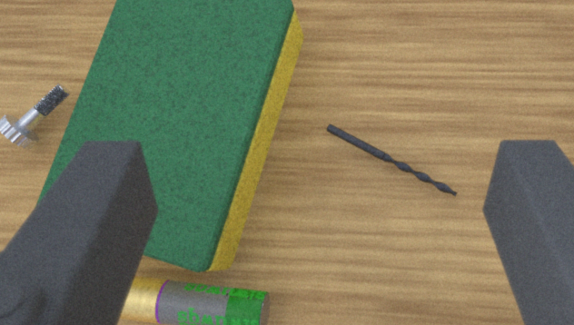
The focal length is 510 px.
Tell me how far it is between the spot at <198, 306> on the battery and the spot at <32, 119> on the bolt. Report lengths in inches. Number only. 3.7
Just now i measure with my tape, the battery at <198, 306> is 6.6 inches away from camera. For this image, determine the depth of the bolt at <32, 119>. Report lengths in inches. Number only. 7.7
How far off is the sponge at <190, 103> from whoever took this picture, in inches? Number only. 6.5
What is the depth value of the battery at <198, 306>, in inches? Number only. 6.6
